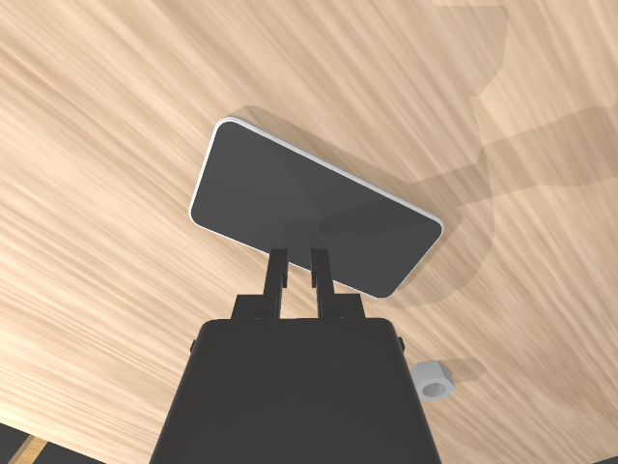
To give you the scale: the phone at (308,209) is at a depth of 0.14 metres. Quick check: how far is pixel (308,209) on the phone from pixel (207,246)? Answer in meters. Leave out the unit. 0.06
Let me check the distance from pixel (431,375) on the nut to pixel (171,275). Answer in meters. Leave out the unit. 0.174
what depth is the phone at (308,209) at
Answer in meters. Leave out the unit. 0.14
